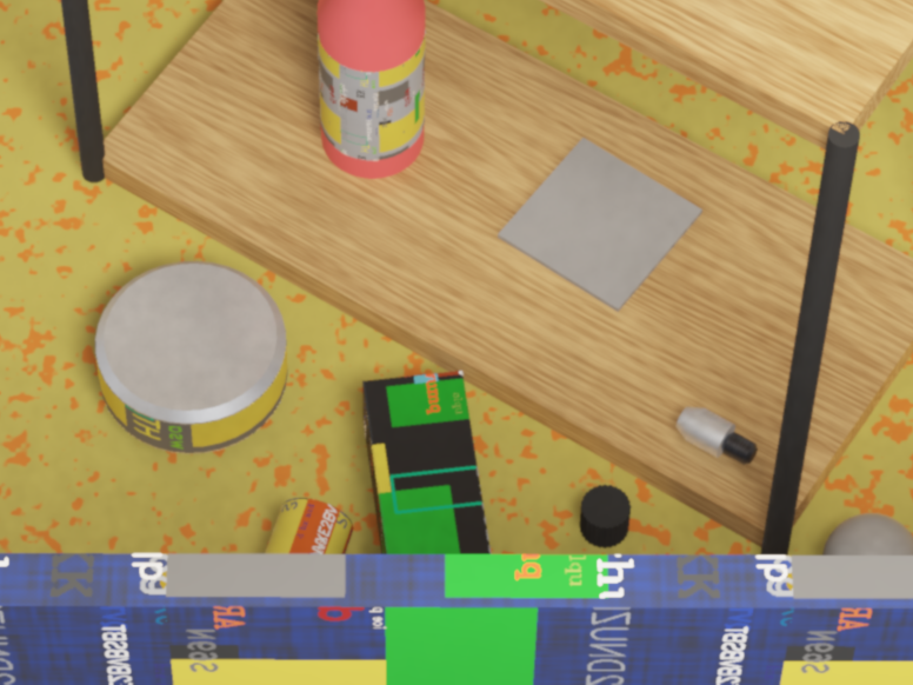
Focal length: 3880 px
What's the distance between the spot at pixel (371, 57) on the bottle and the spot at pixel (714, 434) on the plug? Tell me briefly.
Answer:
About 23 cm apart.
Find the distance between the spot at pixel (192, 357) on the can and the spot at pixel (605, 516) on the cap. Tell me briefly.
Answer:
Close to 20 cm.
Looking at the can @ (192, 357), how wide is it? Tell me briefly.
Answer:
Close to 8 cm.
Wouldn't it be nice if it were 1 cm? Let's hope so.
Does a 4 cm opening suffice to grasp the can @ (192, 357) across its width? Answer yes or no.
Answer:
no
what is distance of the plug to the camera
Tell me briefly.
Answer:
171 cm.
